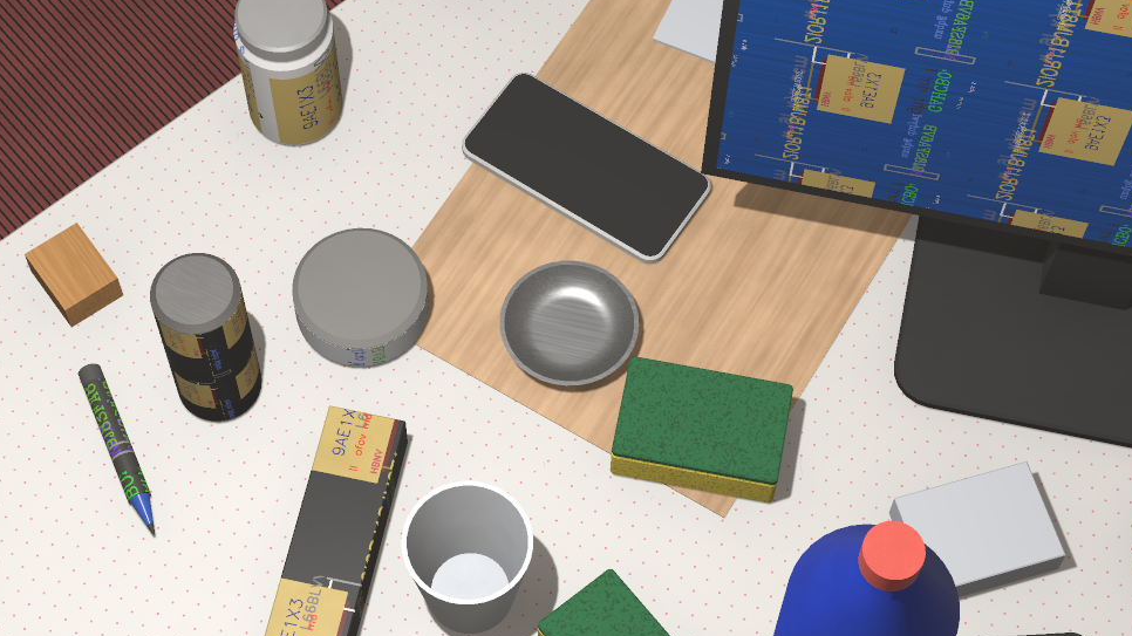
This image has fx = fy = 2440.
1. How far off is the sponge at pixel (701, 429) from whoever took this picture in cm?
149 cm
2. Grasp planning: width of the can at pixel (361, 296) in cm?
8 cm
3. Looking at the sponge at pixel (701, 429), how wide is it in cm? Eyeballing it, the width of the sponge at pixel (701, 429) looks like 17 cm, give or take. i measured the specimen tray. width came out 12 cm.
10 cm
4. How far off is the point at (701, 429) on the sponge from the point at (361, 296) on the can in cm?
23 cm
